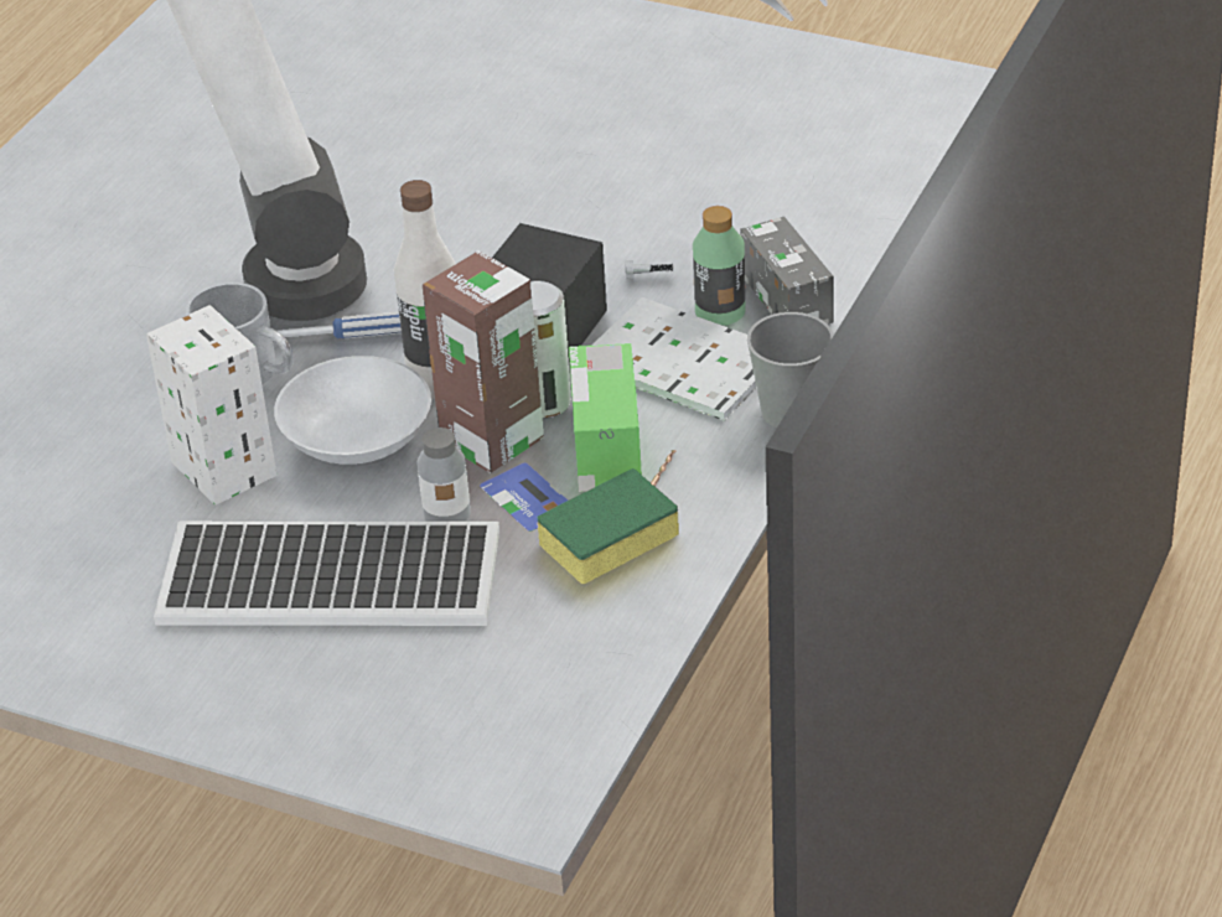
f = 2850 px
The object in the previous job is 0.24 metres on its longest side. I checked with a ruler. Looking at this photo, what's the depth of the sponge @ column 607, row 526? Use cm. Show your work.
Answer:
Real span ≈ 12.0 cm
Opposite edges: (550, 555), (665, 497)
Span in pixels = √((665 − 550)² + (555 − 497)²) = 129 px
Distance from the camera = focal length × real span / span in pixels = 2850 × 12.0 / 129 = 265.1 cm
